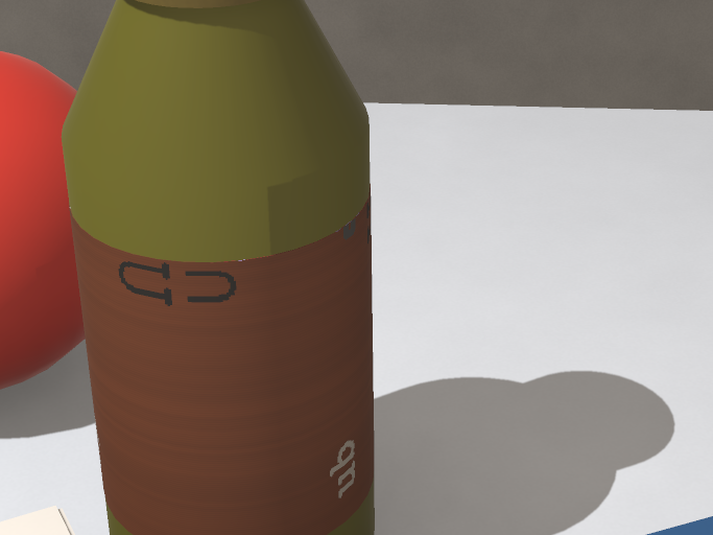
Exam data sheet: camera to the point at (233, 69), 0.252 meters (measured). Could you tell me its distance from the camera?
That's given as 0.252 meters.

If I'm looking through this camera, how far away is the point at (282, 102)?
The depth is 0.256 meters.

